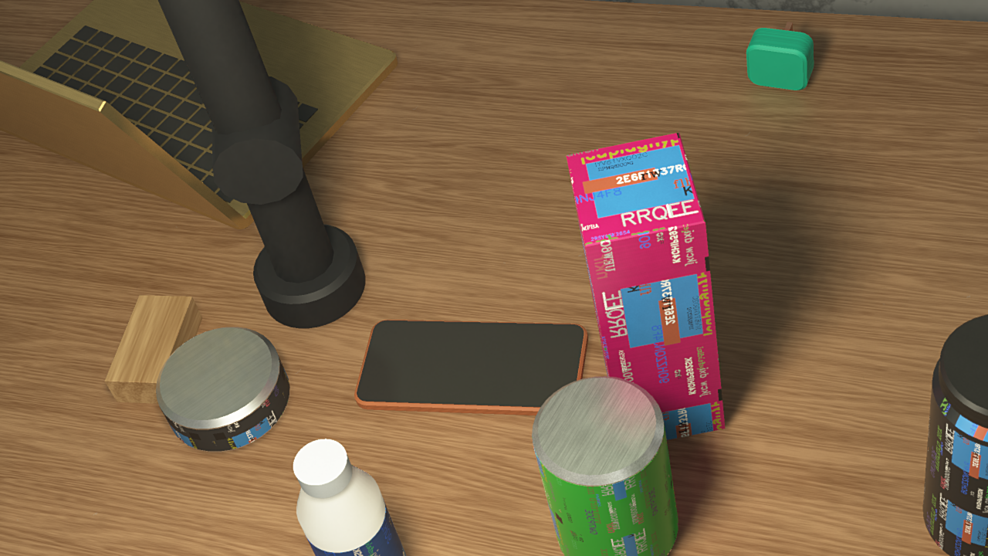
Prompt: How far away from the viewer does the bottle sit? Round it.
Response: 85cm

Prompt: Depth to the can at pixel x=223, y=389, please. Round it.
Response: 102cm

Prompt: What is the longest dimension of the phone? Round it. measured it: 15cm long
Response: 15cm

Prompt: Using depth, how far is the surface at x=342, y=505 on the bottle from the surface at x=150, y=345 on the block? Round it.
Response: 28cm

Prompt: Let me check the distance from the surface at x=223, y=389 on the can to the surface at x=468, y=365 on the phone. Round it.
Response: 16cm

